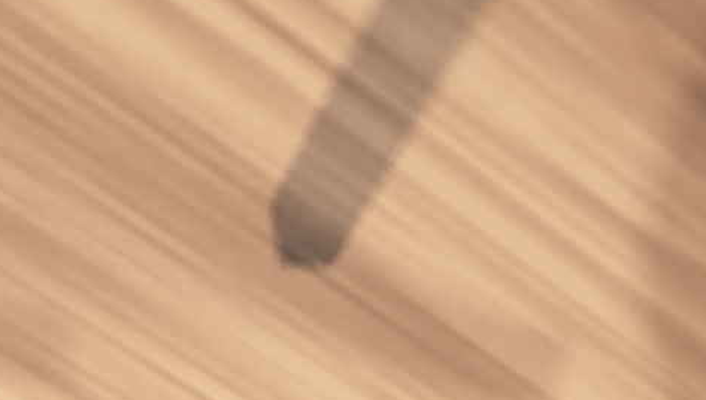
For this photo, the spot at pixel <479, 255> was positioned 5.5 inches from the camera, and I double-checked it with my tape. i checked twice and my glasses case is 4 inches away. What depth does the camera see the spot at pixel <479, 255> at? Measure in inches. Depth: 5.5 inches.
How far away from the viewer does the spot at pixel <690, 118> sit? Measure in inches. Depth: 5.1 inches.
